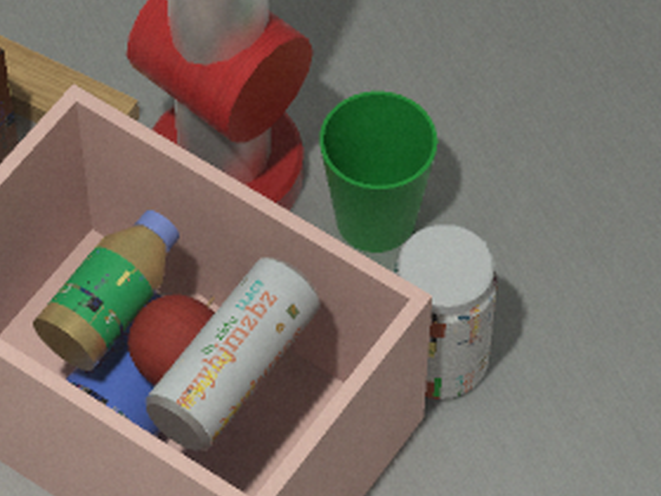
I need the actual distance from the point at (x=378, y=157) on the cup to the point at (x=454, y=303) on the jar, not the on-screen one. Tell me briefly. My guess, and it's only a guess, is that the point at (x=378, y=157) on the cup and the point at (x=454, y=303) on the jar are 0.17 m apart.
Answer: About 0.21 m.
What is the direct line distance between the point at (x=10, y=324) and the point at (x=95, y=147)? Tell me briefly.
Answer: ~0.16 m
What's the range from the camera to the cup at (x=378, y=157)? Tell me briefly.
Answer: Approximately 2.06 m.
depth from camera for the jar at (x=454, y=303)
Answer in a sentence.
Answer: That's 1.88 m.
